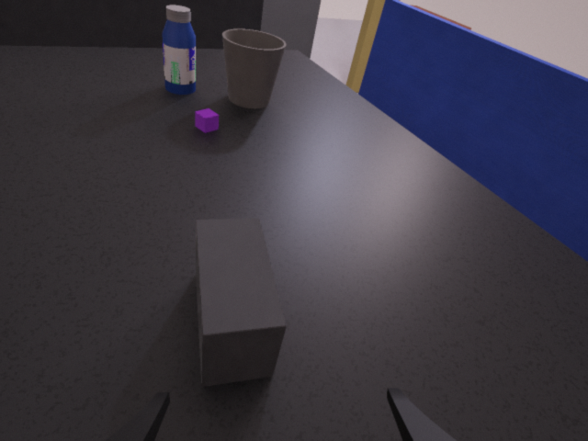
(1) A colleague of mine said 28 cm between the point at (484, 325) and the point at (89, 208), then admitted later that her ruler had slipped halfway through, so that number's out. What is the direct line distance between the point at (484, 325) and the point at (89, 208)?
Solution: Around 35.1 cm.
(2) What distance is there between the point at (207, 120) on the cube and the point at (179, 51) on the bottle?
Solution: Around 12.1 cm.
